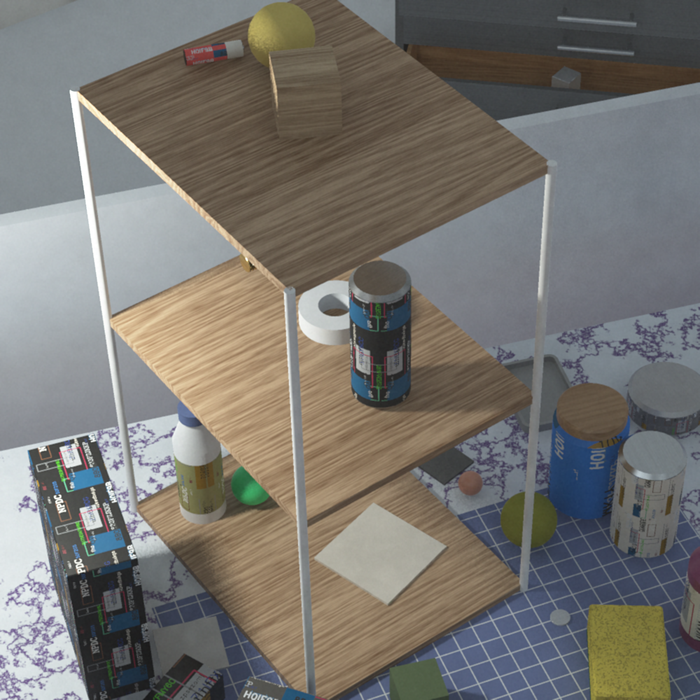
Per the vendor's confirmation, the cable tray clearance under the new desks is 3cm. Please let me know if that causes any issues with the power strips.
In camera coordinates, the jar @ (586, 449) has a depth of 188cm.
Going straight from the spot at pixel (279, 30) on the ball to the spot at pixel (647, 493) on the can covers 59cm.
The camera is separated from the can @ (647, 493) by 185cm.
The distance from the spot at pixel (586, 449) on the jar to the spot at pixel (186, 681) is 45cm.
